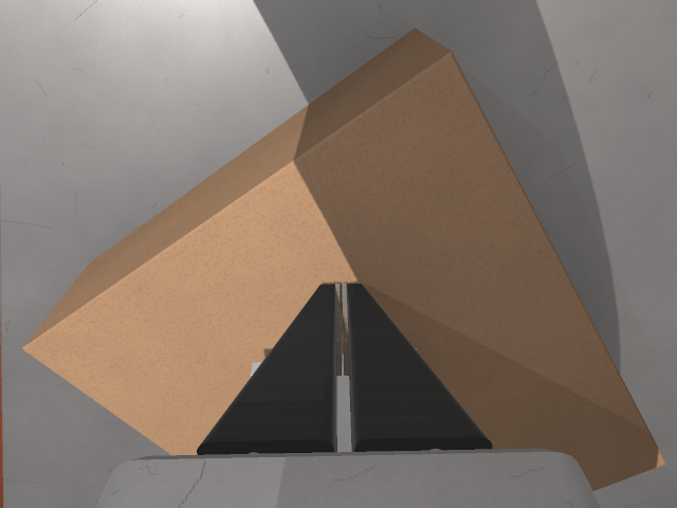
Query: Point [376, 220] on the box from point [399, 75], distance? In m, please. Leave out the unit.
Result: 0.046
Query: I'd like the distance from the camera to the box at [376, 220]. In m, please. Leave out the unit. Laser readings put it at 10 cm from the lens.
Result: 0.1
